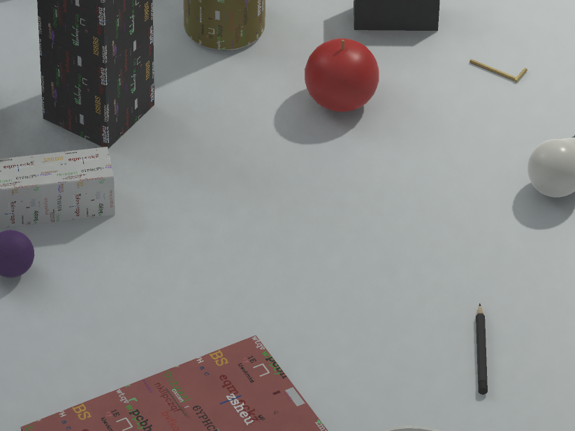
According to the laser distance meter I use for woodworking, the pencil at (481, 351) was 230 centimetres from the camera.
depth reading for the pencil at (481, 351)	230 centimetres.
